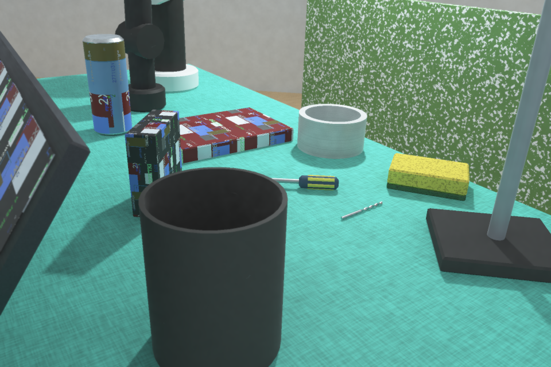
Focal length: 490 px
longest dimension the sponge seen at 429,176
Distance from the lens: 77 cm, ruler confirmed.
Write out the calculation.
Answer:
Distance = 77.0 cm (given)
Endpoints: (389, 169), (468, 182)
Span in the image = √((468 − 389)² + (182 − 169)²) = 80 px
Real span = distance × span in the image / focal length = 77.0 × 80 / 490 = 12.6 cm
